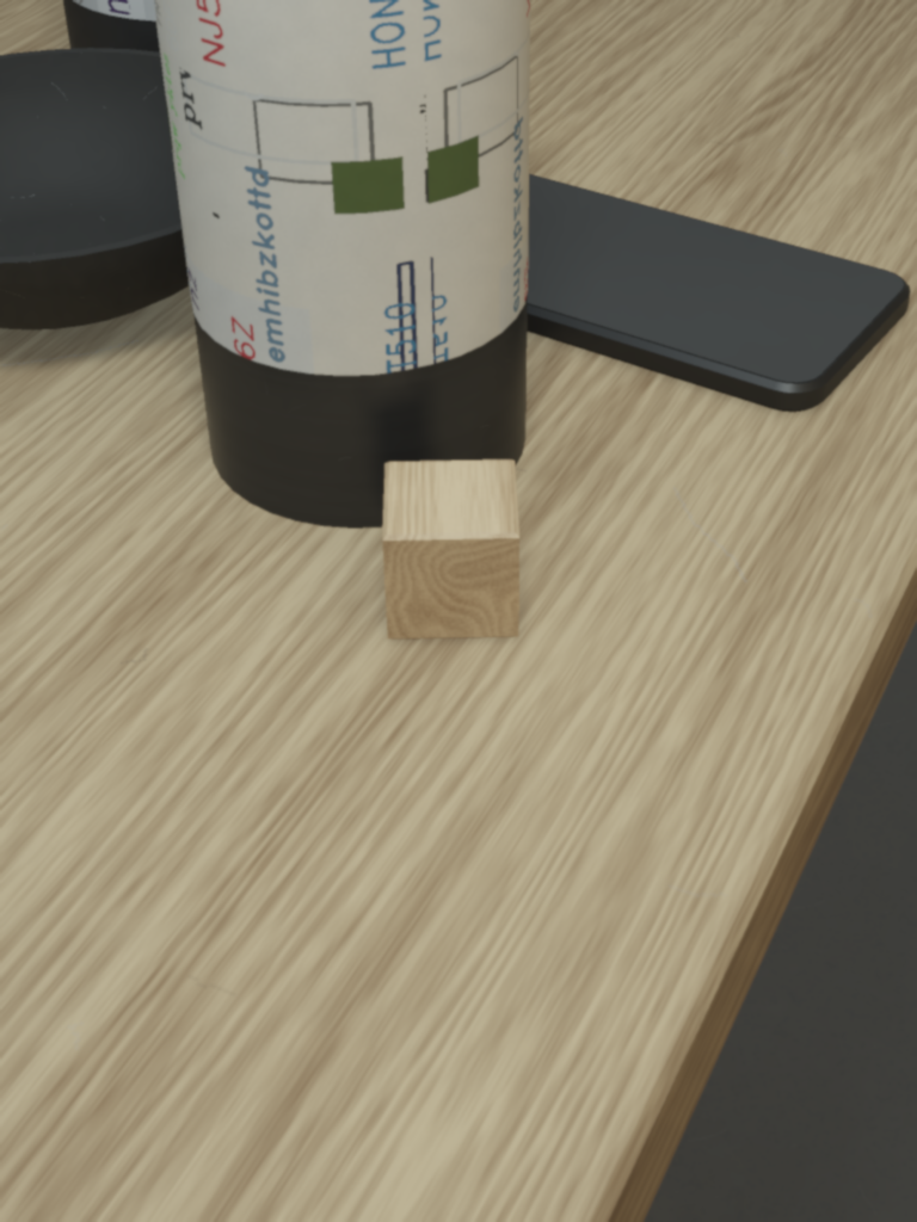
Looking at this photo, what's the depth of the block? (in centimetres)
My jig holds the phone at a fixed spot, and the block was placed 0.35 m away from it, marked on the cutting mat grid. 35 centimetres
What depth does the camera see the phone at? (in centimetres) About 45.9 centimetres
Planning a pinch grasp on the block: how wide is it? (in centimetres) About 2.7 centimetres
